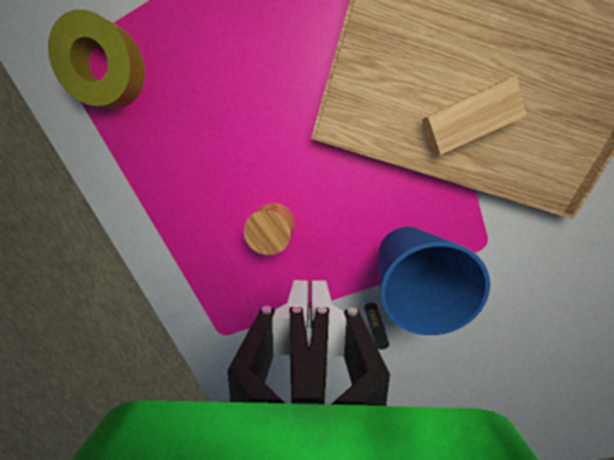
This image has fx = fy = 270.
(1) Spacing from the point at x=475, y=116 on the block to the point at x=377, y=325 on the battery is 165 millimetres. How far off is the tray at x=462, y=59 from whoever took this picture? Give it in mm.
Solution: Approx. 171 millimetres
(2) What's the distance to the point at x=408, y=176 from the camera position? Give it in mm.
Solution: Approx. 197 millimetres
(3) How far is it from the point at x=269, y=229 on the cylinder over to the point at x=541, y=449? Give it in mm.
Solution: Approx. 338 millimetres
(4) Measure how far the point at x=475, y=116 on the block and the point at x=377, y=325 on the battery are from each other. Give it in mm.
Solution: 165 millimetres
